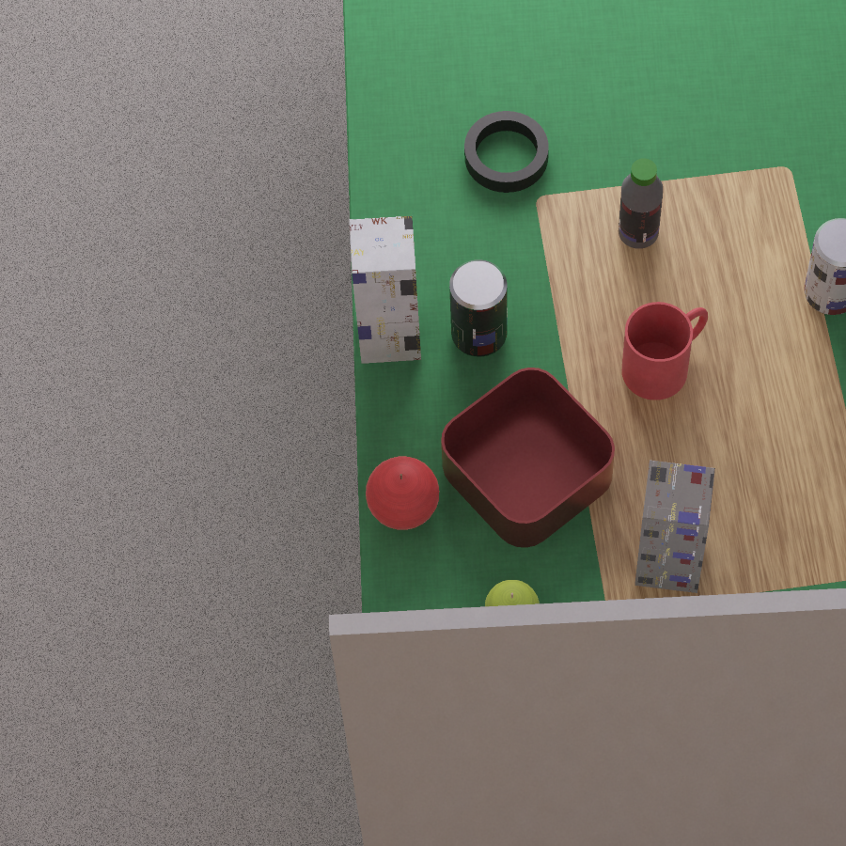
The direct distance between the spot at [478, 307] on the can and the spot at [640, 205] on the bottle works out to 0.24 metres.
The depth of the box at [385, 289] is 2.89 metres.
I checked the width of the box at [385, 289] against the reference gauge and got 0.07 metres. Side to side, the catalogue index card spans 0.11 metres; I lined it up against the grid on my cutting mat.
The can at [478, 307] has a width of 0.06 metres.
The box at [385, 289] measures 0.07 metres across.
